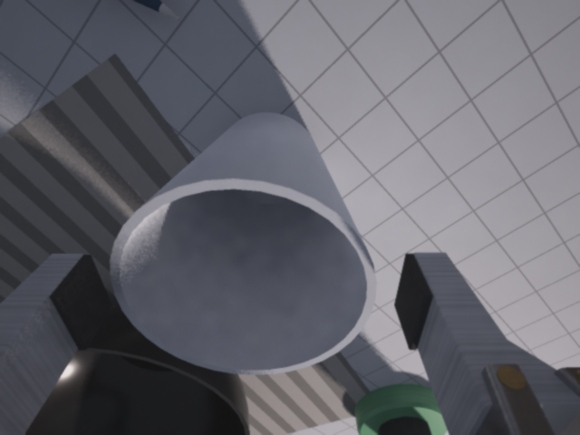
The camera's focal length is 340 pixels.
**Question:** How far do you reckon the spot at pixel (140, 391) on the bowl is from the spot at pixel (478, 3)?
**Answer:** The straight-line distance between the spot at pixel (140, 391) on the bowl and the spot at pixel (478, 3) is 38.2 centimetres.

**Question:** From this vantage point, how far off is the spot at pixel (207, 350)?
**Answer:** The camera sees the spot at pixel (207, 350) at a depth of 13.4 centimetres.

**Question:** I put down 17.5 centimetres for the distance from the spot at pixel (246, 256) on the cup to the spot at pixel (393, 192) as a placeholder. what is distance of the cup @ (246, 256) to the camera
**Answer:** The depth of the cup @ (246, 256) is 17.7 centimetres.

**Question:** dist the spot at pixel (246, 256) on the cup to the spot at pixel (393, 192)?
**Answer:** Going straight from the spot at pixel (246, 256) on the cup to the spot at pixel (393, 192) covers 10.3 centimetres.

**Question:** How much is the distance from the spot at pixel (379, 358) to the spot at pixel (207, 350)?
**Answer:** Taking depth into account, the spot at pixel (379, 358) and the spot at pixel (207, 350) are 21.8 centimetres apart.

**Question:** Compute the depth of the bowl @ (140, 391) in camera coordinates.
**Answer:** In camera coordinates, the bowl @ (140, 391) has a depth of 31.5 centimetres.

